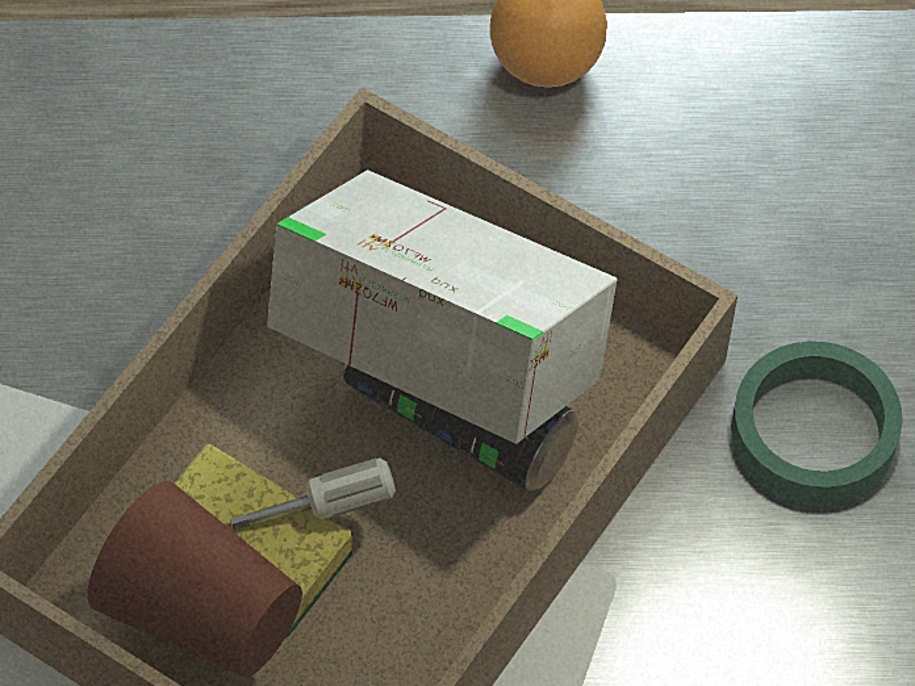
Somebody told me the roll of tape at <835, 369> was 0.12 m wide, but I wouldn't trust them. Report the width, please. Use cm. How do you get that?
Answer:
Depth ≈ 164.9 cm
Edge pixels: (735, 407), (898, 440)
Apparent span = sqrt((898 - 735)^2 + (440 - 407)^2) = 166 px
Focal length ≈ 2870 px
Actual span = depth * apparent span / focal length = 164.9 * 166 / 2870 = 9.5 cm
